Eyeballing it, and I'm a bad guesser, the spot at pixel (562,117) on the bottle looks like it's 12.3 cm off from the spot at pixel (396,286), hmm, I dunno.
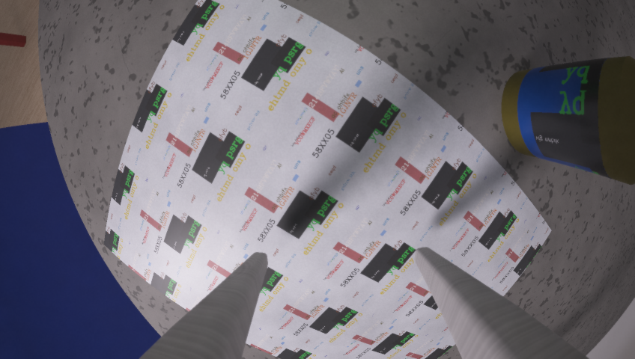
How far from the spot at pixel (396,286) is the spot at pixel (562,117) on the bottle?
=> 13.4 cm.
